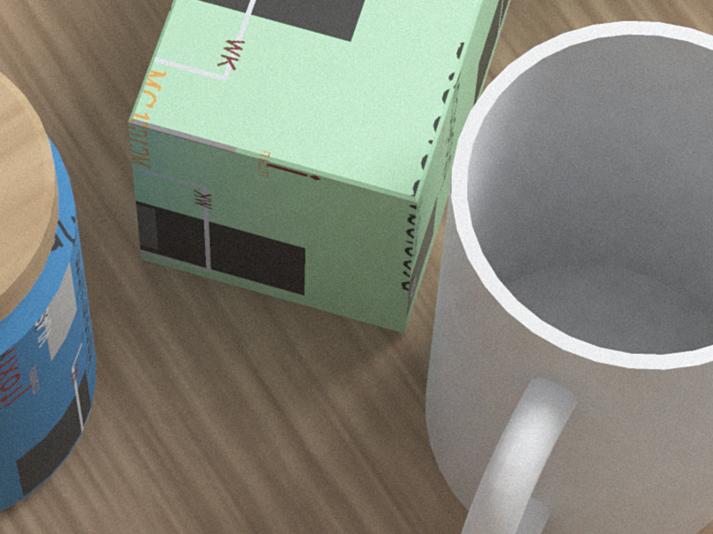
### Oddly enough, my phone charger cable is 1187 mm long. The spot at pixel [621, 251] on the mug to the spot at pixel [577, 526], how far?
Roughly 73 mm

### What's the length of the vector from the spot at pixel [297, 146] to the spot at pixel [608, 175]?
Roughly 71 mm

